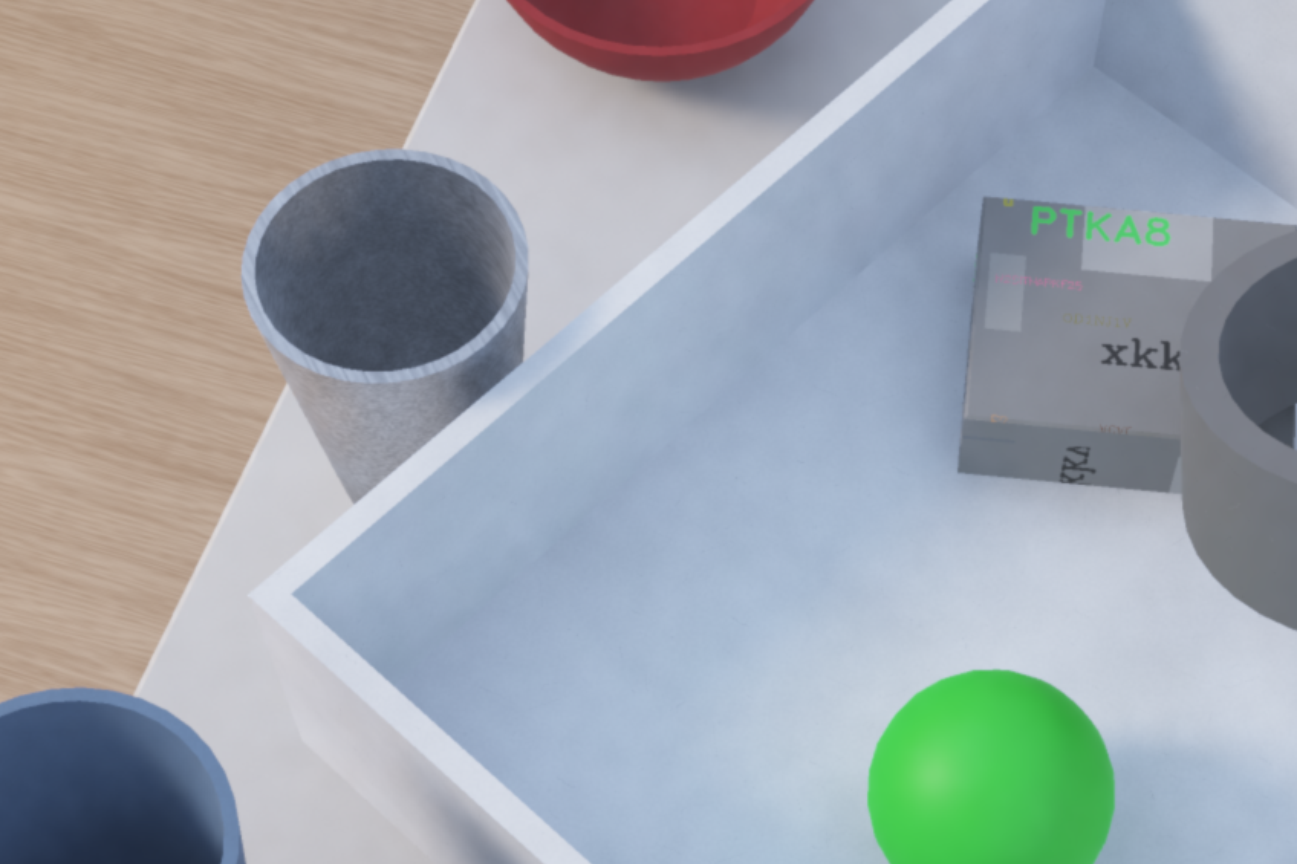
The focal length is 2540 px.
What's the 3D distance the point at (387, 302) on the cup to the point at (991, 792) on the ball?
20.4 cm
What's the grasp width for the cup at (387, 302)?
6.4 cm
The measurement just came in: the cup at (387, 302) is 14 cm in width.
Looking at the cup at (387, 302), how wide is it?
14 cm
